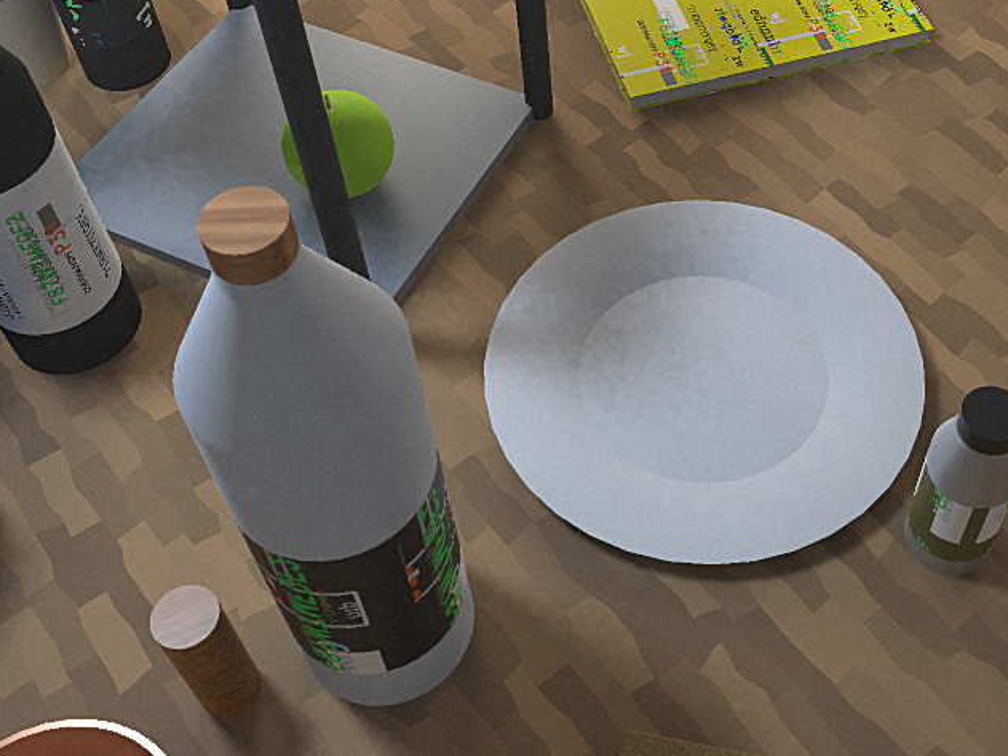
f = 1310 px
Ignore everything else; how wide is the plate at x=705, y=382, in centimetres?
25 cm
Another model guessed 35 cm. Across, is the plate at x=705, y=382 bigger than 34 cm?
No
